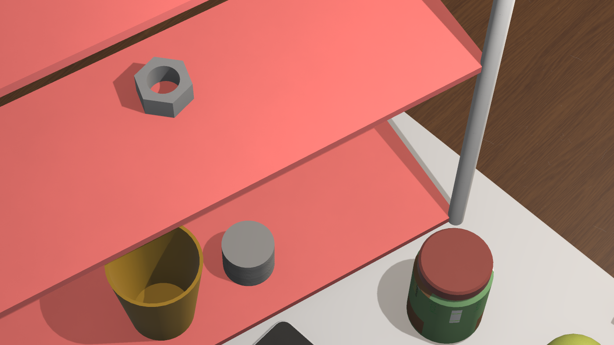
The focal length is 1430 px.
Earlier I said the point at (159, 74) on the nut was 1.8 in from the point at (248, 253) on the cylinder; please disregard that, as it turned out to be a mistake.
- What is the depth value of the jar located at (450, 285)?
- It's 46.1 in away.
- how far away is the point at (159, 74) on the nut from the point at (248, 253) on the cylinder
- I'd say 9.1 in.
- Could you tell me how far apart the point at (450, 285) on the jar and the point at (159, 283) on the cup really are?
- Estimated: 10.5 in.
